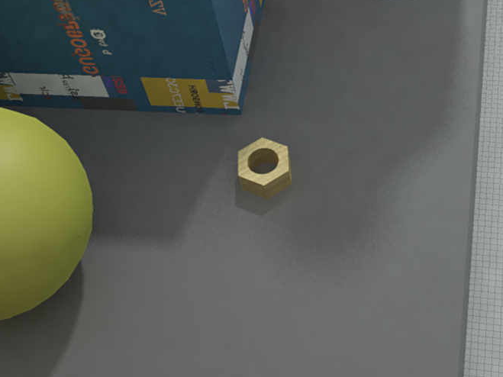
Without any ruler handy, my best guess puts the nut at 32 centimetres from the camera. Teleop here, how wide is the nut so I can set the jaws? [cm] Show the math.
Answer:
Distance ≈ 34.3 cm
Endpoints: (238, 169), (290, 166)
Size in pixels = sqrt((290 - 238)^2 + (169 - 166)^2) = 52 px
Focal length ≈ 900 px
True size = distance * size in pixels / focal length = 34.3 * 52 / 900 = 2.0 cm
